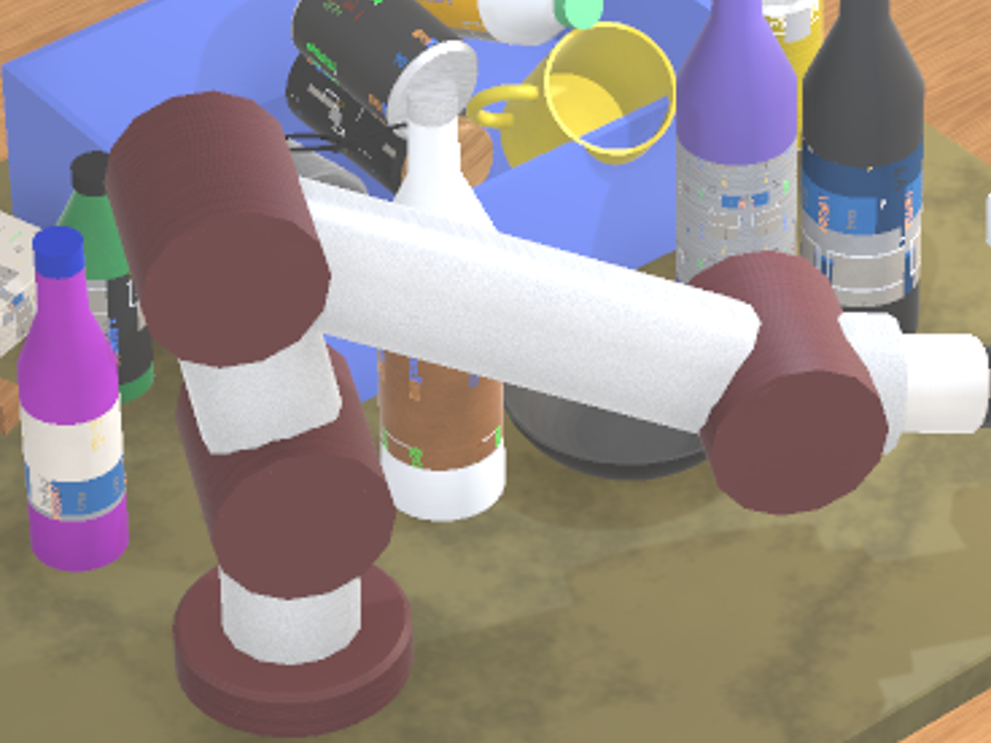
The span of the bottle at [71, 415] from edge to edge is 0.06 meters.
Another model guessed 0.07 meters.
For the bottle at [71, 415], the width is 0.06 meters.
